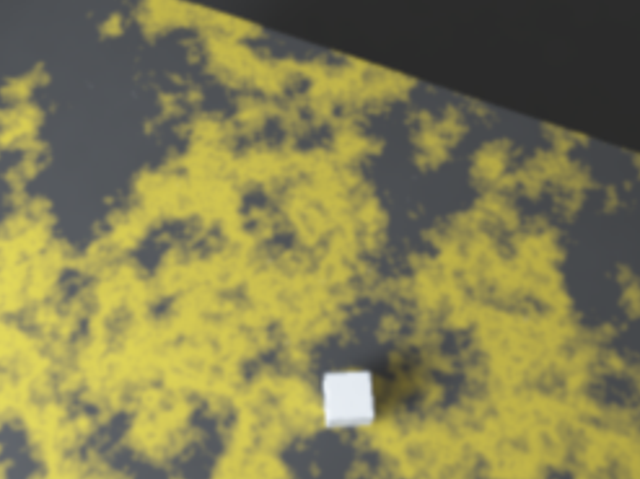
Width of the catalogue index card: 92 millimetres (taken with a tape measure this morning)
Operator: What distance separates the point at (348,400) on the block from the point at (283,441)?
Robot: 48 millimetres
